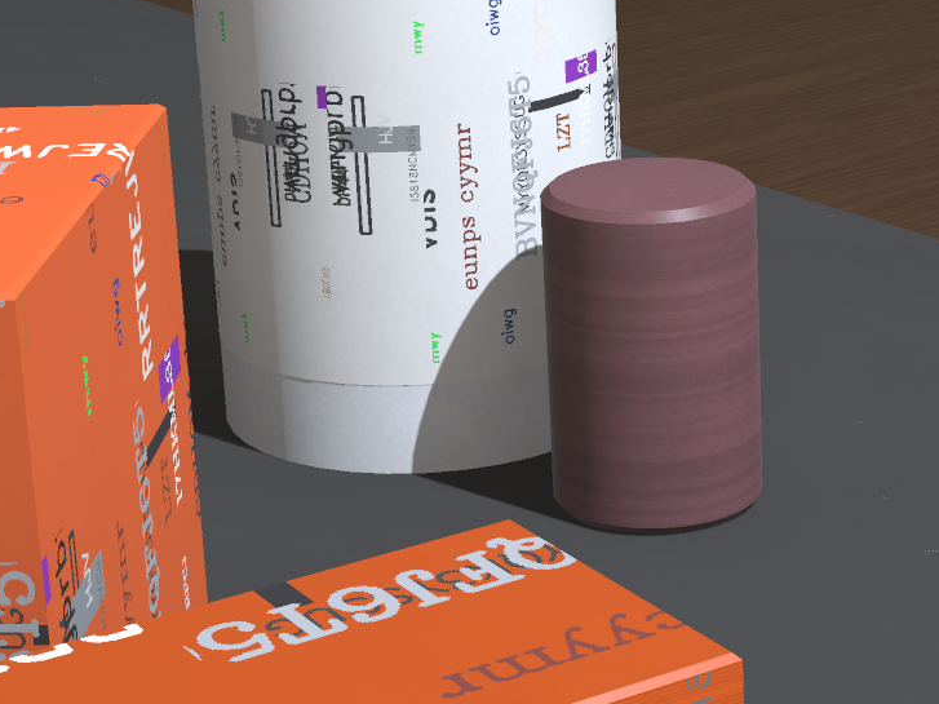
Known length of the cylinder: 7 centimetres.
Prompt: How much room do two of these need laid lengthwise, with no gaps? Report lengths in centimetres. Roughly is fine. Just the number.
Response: 14

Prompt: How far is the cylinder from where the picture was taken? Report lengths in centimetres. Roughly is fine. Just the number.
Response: 51

